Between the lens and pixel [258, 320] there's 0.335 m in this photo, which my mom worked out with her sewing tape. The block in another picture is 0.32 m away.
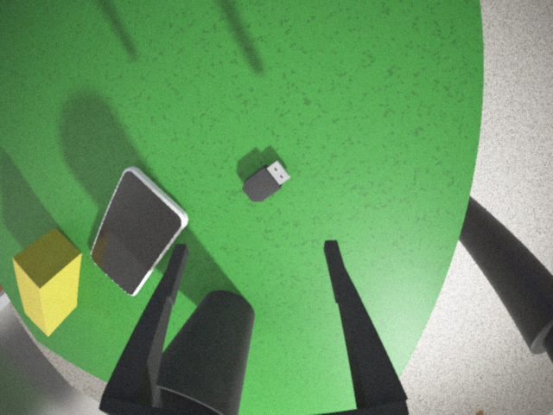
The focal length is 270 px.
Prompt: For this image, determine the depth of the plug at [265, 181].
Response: 0.241 m

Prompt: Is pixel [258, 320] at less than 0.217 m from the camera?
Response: No

